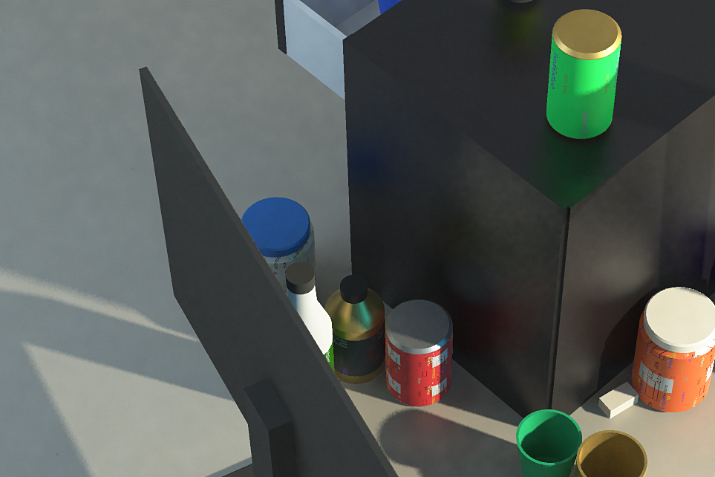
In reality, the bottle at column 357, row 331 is 0.2 ft wide.
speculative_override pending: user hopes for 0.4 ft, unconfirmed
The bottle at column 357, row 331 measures 0.2 ft across.
